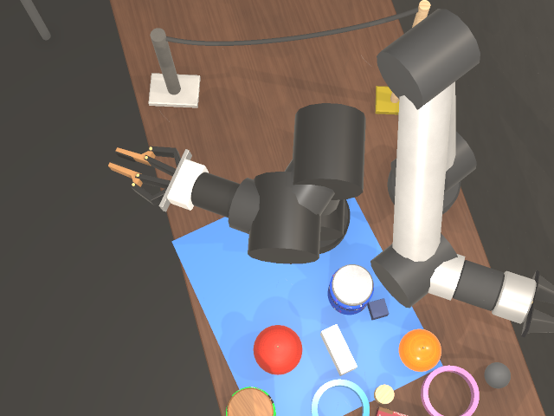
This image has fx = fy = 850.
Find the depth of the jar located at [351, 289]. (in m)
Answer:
1.37
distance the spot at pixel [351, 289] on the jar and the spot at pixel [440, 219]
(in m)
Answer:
0.19
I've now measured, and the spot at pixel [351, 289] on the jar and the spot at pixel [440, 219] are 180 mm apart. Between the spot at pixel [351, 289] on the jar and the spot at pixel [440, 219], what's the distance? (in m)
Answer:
0.18
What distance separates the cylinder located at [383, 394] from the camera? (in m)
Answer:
1.29
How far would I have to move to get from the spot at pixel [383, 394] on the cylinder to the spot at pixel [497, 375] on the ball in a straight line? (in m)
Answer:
0.17
